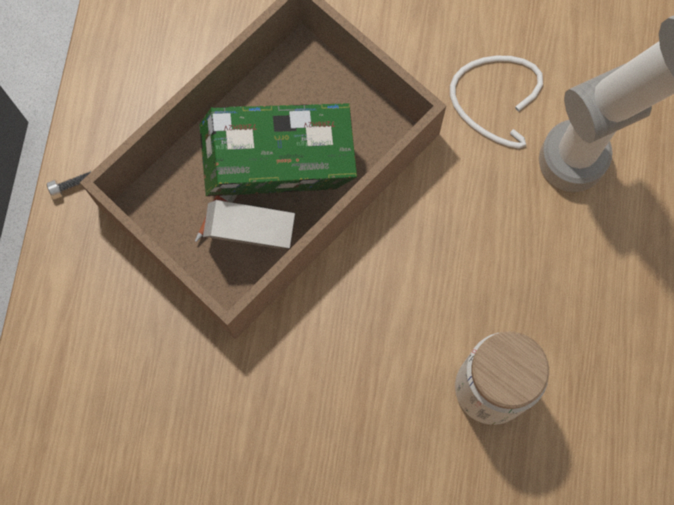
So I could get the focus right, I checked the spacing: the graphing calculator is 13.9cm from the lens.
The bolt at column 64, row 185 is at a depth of 105.3cm.
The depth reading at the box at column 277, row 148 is 97.1cm.
